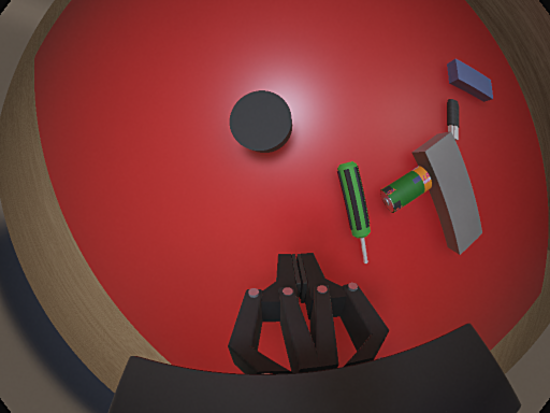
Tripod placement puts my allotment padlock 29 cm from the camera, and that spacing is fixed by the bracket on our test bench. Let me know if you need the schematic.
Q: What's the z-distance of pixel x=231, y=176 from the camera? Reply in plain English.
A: Seen from the camera, pixel x=231, y=176 lies at a depth of 20.6 cm.
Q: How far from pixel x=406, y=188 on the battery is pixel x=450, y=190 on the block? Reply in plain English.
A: Taking depth into account, pixel x=450, y=190 on the block and pixel x=406, y=188 on the battery are 5.7 cm apart.
